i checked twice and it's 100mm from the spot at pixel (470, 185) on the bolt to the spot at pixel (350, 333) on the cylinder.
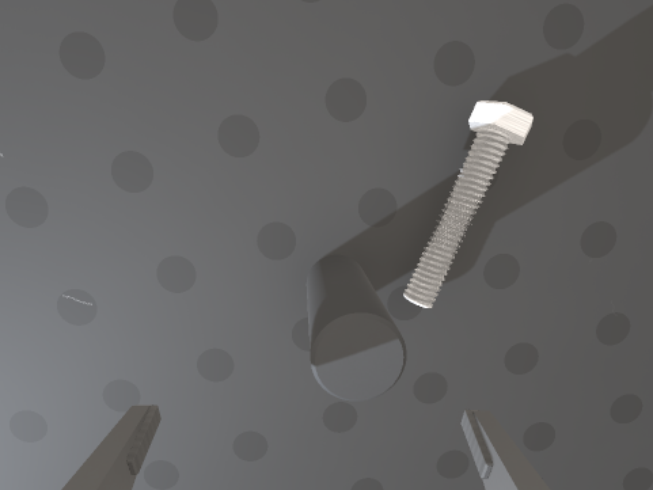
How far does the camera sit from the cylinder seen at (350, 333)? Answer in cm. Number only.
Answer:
12.2
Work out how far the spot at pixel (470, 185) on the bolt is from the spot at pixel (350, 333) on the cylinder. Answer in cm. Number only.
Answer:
10
